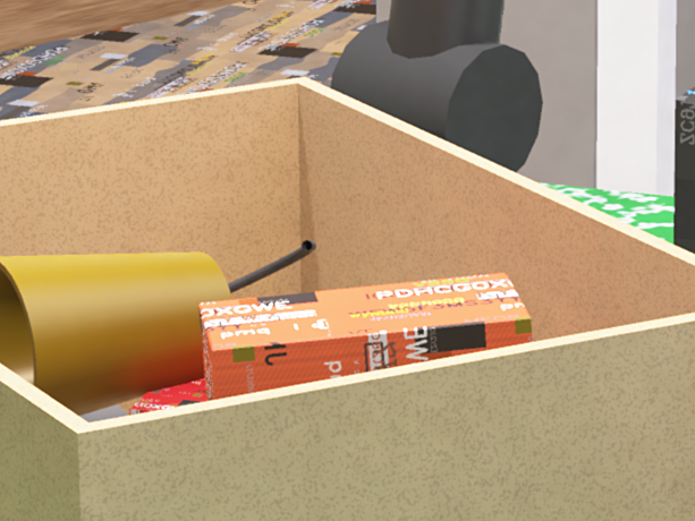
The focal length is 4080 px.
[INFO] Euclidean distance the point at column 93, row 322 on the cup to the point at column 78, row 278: 0.02 metres
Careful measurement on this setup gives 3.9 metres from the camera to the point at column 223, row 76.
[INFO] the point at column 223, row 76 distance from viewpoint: 3.9 metres
